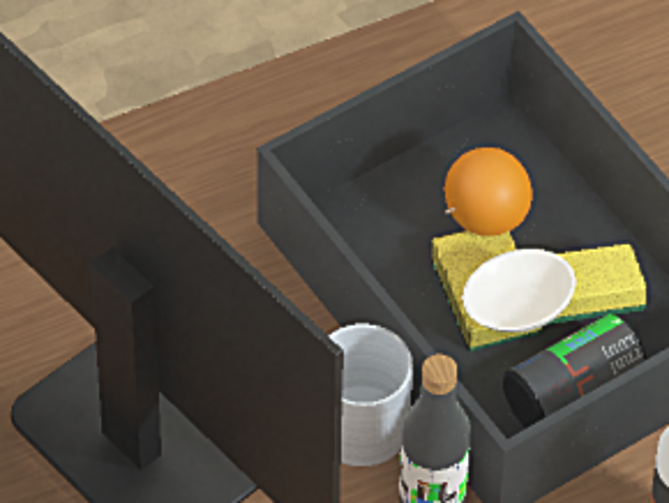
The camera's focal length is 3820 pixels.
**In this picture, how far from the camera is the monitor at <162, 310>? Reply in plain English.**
3.29 metres, roughly.

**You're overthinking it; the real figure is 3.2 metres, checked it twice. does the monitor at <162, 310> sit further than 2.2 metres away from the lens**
yes

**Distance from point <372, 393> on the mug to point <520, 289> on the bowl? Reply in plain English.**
I get 0.16 metres.

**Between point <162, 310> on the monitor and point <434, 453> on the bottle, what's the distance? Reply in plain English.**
0.26 metres

